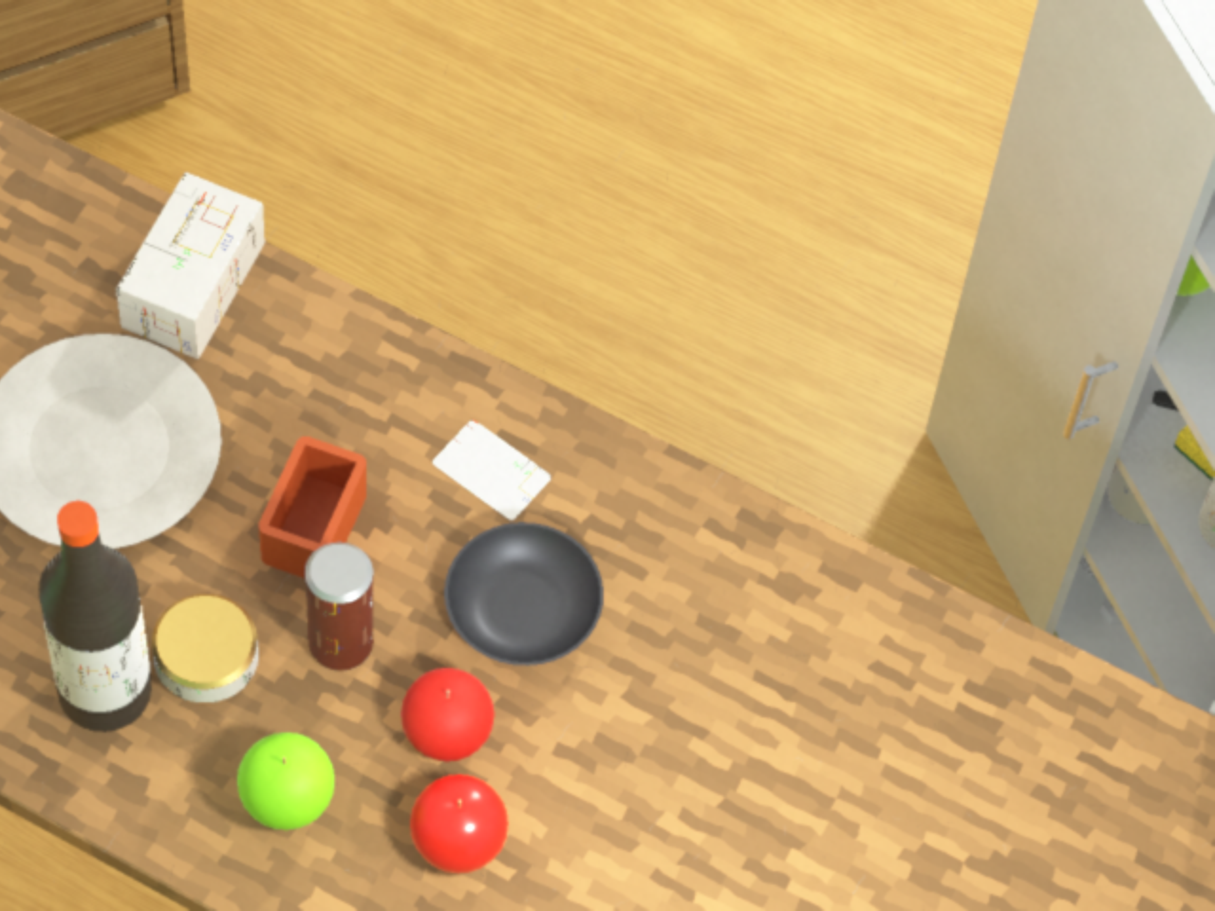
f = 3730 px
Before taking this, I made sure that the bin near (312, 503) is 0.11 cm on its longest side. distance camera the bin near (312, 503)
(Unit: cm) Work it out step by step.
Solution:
0.11 cm can't be right, so I'll go by the picture.
True size ≈ 11.1 cm
Endpoints: (284, 570), (341, 448)
Size in the image = √((341 − 284)² + (570 − 448)²) = 135 px
Distance = focal length × true size ÷ size in the image = 3730 × 11.1 ÷ 135 = 306.7 cm
